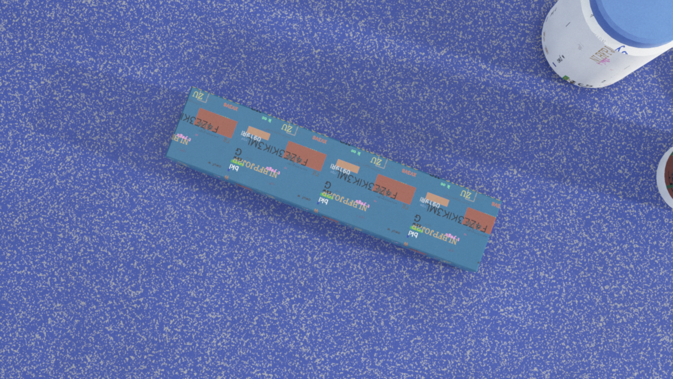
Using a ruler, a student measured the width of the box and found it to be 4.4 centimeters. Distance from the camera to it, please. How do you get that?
Physical span = 4.4 cm (as stated)
Endpoints: (319, 216), (346, 143)
Span in the image = sqrt((346 - 319)^2 + (216 - 143)^2) = 78 px
Focal length: about 980 px
Depth = focal length * physical span / span in the image = 980 * 4.4 / 78 = 55.3 cm
